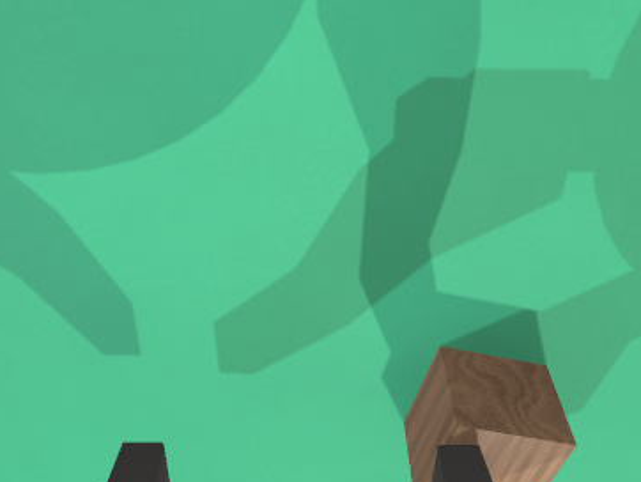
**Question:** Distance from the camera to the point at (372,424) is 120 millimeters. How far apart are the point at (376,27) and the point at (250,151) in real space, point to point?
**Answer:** 22 millimeters

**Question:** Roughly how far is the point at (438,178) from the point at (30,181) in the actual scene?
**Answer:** 54 millimeters

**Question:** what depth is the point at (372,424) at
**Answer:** 120 millimeters

